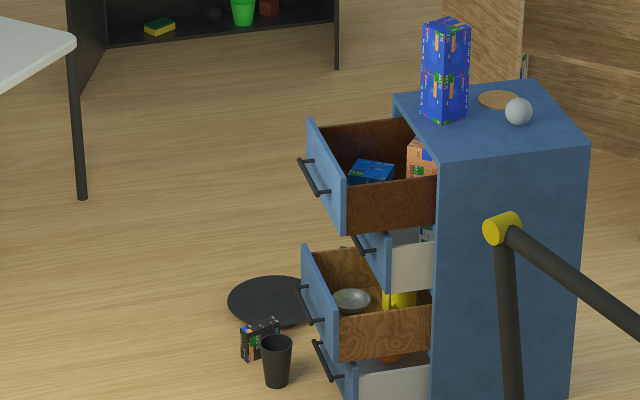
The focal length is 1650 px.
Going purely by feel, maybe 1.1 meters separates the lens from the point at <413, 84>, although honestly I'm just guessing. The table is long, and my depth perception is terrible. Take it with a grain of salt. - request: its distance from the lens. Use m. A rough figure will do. approximately 4.9 meters
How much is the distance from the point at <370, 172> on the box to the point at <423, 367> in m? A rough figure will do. approximately 0.4 meters
